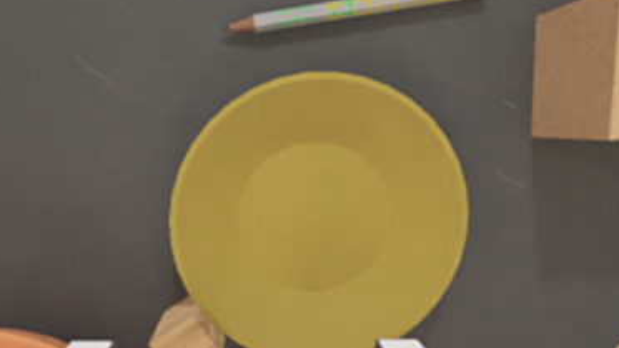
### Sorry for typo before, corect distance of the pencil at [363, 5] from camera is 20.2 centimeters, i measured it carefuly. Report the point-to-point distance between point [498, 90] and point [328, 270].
approx. 11.9 centimeters

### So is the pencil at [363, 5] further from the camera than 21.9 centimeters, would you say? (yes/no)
no

